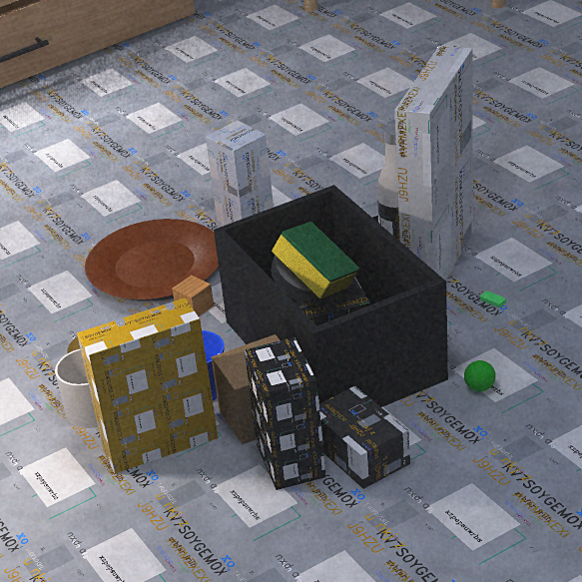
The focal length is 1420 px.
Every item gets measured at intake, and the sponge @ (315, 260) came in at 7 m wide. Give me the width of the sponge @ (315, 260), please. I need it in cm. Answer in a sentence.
Roughly 7 cm. The 7 m figure must have the wrong number or unit.

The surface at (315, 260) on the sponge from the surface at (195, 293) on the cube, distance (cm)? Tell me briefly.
Around 26 cm, point to point.

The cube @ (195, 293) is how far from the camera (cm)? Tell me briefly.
217 cm.

